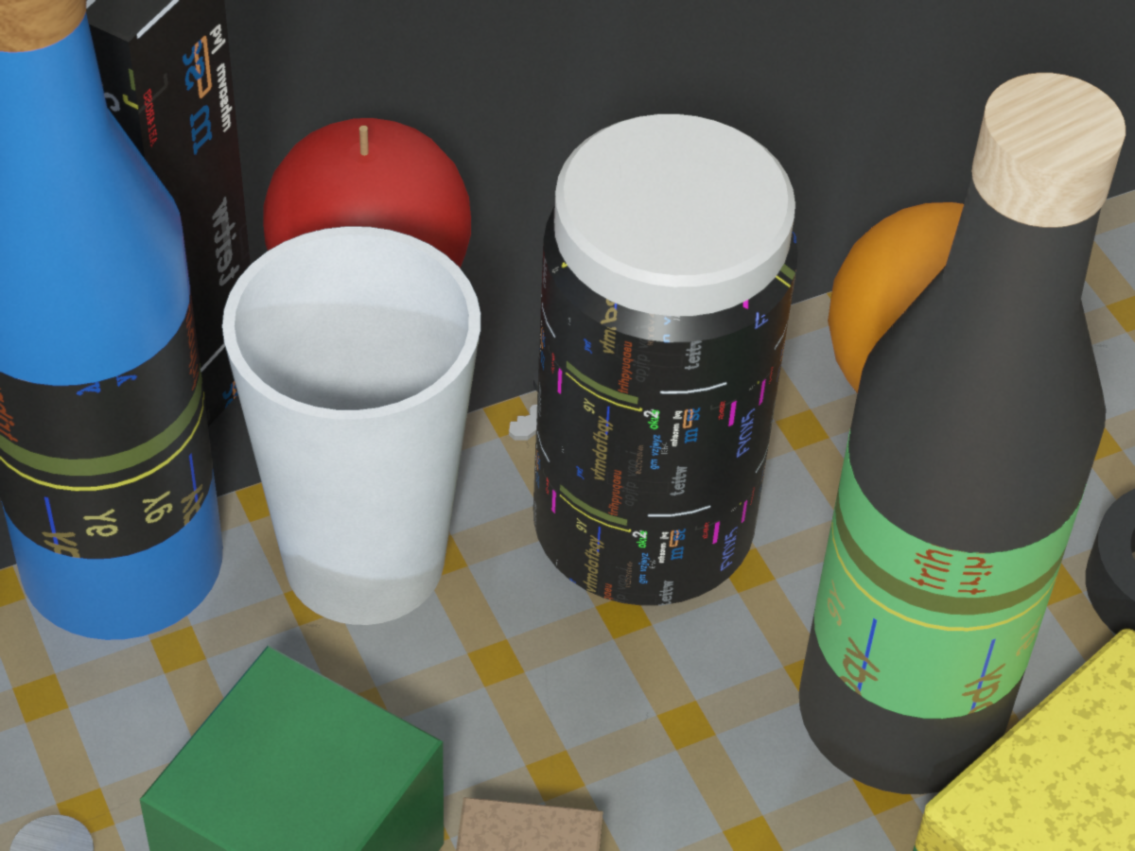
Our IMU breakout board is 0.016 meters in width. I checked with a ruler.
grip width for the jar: 0.065 meters
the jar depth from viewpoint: 0.625 meters
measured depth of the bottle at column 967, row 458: 0.571 meters
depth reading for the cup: 0.64 meters
